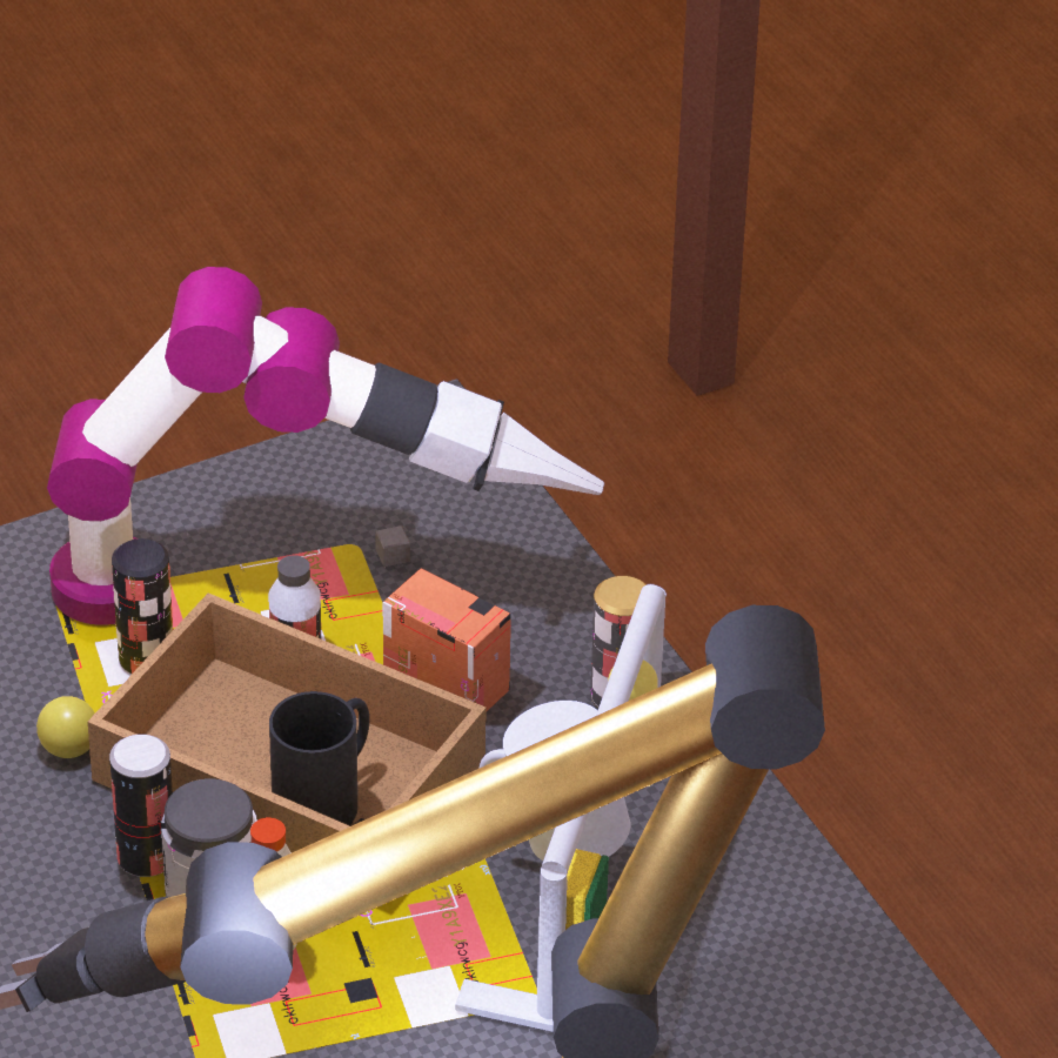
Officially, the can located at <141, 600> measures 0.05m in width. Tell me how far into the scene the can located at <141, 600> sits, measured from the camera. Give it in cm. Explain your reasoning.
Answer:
Real size ≈ 5.0 cm (given)
Opposite edges: (115, 607), (171, 603)
Size in pixels = √((171 − 115)² + (607 − 603)²) = 56 px
Focal length ≈ 3990 px
Depth = focal length × real size / size in pixels = 3990 × 5.0 / 56 = 356.2 cm
